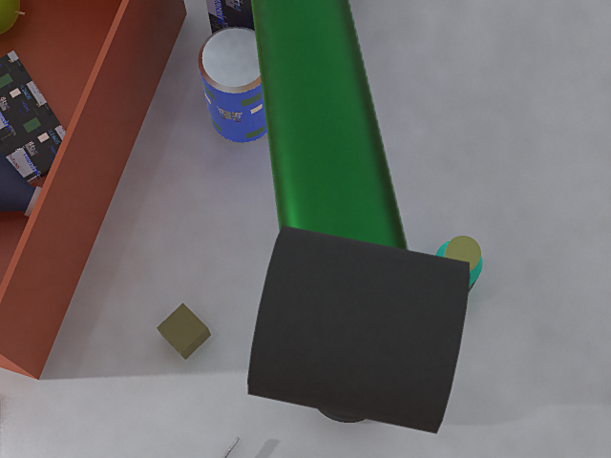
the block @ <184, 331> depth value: 37 in
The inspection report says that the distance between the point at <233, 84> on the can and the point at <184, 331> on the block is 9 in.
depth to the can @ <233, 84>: 36 in
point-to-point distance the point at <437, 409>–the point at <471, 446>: 25 in
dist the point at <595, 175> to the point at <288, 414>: 15 in
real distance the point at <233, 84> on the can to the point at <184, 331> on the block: 9 in
